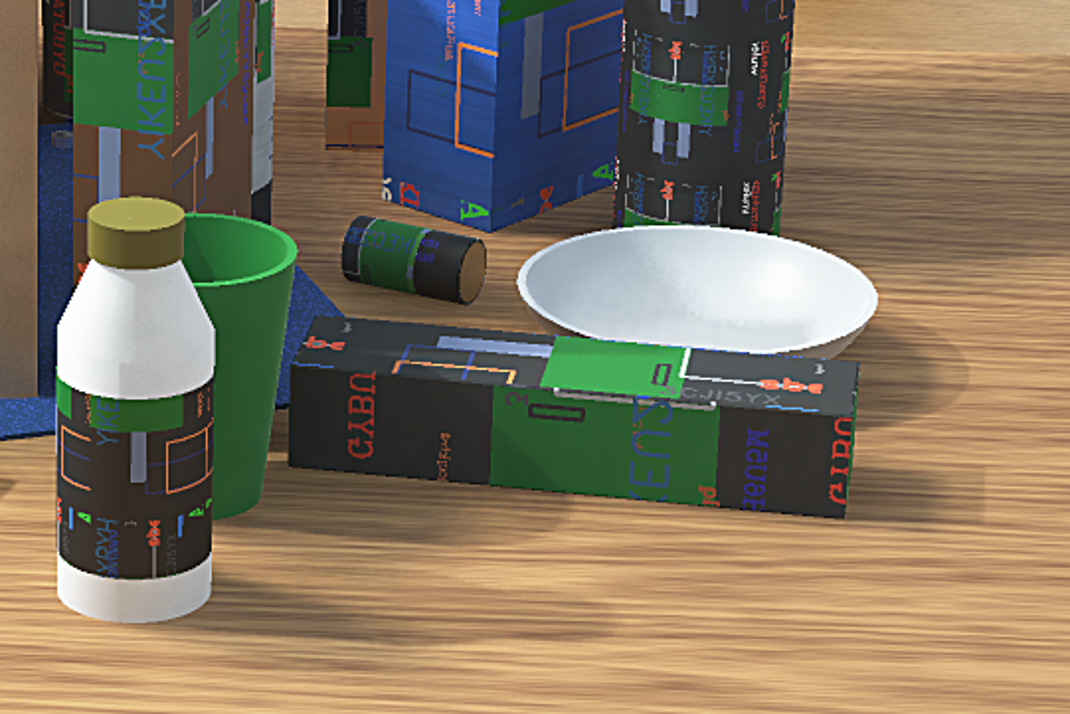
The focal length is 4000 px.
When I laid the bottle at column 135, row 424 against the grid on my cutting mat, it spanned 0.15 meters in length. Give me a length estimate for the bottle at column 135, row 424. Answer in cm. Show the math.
Real size ~ 15.0 cm (from the question)
So the length is 15.0 cm.
